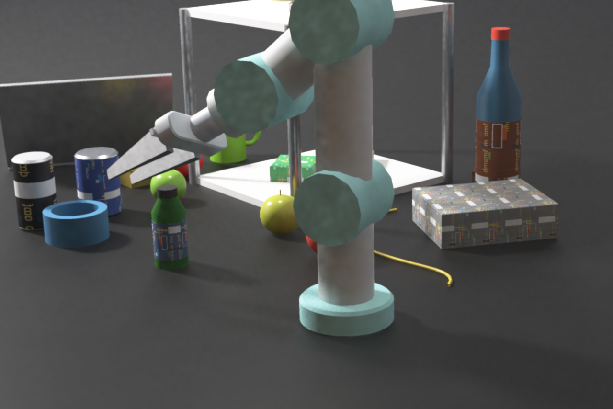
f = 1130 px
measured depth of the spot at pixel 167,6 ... 4.81 m
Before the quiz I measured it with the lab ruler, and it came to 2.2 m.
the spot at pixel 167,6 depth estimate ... 2.2 m
